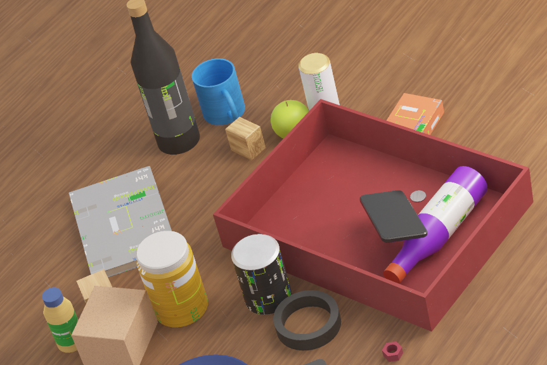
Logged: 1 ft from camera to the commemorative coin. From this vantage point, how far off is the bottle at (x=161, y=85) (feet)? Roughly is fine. 9 ft.
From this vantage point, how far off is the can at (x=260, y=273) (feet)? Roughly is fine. 8 ft.
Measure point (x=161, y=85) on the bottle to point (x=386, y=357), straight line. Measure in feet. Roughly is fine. 2 ft.
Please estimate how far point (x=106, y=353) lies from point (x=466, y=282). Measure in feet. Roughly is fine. 2 ft.
